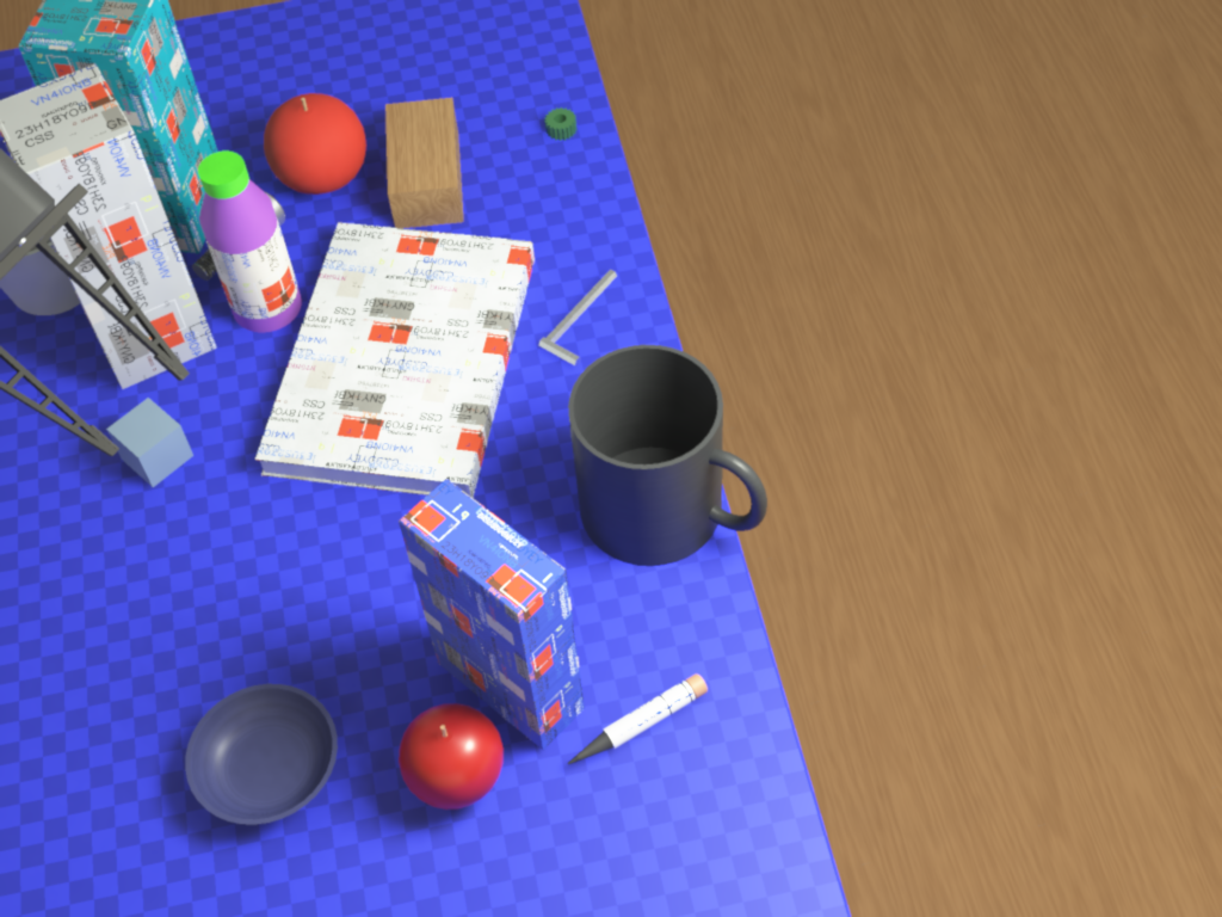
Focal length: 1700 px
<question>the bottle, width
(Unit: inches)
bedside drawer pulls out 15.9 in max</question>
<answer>Around 1.9 in</answer>
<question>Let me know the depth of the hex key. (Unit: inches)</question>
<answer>Around 46.5 in</answer>
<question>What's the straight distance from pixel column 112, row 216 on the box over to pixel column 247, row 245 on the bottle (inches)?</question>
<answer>Around 3.8 in</answer>
